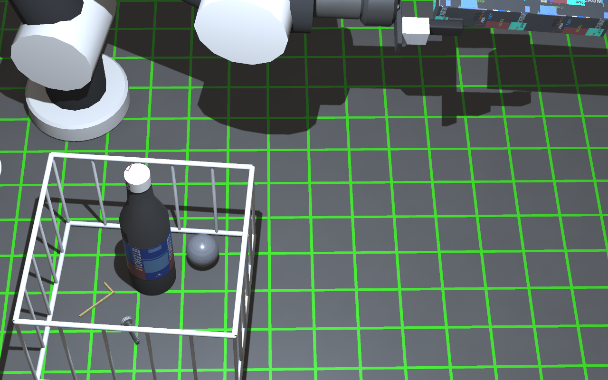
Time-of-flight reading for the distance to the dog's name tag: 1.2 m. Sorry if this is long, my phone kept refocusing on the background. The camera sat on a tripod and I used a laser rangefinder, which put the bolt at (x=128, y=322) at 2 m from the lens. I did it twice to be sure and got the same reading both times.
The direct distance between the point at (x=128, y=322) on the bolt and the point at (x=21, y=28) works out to 0.5 m.
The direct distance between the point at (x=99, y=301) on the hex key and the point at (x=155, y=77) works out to 0.5 m.
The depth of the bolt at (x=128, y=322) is 2 m.
